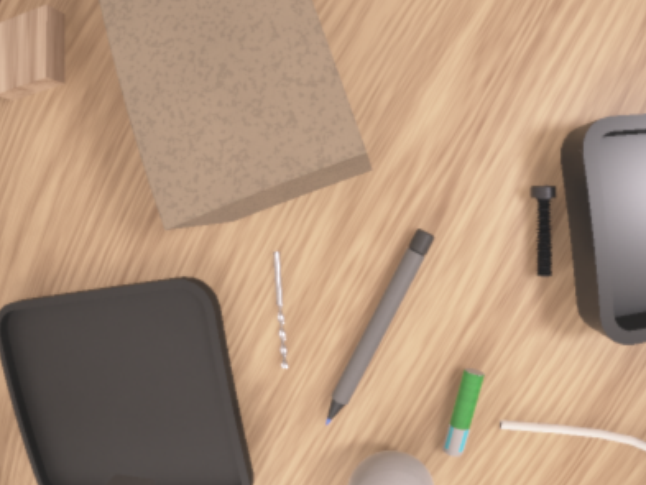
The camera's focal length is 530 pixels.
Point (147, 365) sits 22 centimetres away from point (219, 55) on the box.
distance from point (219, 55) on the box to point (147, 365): 22 centimetres.
